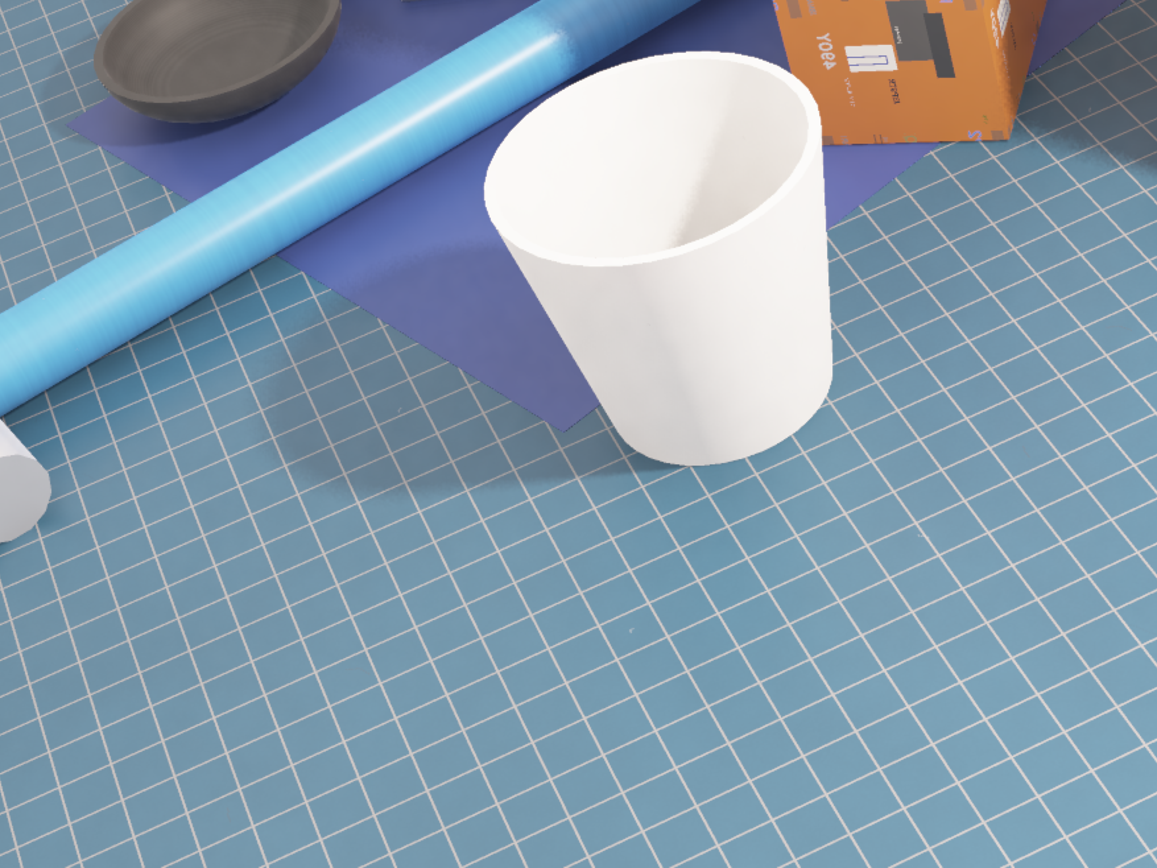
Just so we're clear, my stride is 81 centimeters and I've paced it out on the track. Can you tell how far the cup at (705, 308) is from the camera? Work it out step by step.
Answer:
Real span ≈ 7.6 cm
Edge pixels: (560, 332), (822, 175)
Span in the image = √((822 - 560)² + (332 - 175)²) = 305 px
Focal length ≈ 2920 px
Distance = focal length × real span / span in the image = 2920 × 7.6 / 305 = 72.8 cm
